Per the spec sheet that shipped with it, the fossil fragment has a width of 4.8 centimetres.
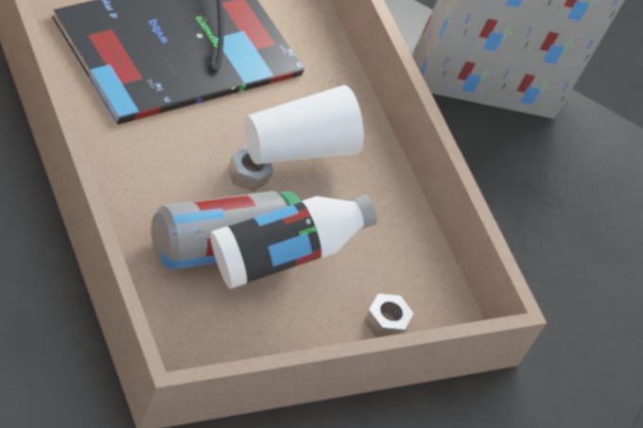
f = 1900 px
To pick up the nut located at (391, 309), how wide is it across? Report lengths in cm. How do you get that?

Distance: about 183.3 cm
Endpoints: (370, 307), (405, 326)
Size in the image = sqrt((405 - 370)^2 + (326 - 307)^2) = 40 px
Actual size = distance * size in the image / focal length = 183.3 * 40 / 1900 = 3.9 cm
